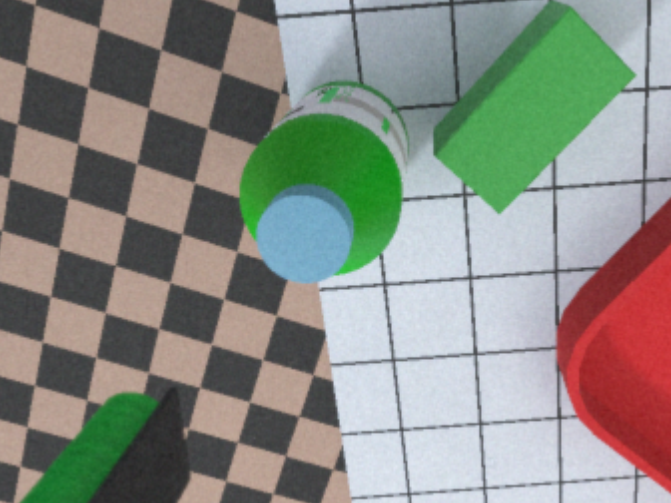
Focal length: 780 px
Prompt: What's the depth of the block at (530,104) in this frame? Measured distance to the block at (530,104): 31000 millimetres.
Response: That 31000 millimetres doesn't fit this picture. I'd estimate 315 millimetres.

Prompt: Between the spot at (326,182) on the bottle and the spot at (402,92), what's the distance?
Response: 126 millimetres.

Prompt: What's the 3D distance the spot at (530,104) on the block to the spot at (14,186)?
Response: 258 millimetres.

